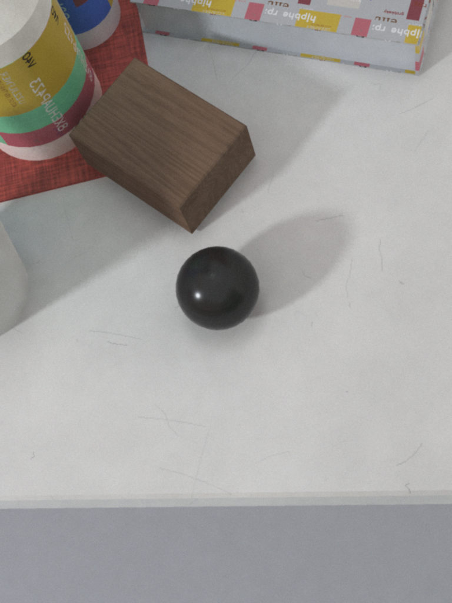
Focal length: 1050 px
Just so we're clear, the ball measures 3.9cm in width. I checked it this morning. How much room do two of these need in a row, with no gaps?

7.8cm

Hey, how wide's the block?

7.9cm

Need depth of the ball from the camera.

47.8cm

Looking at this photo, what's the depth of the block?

51.3cm

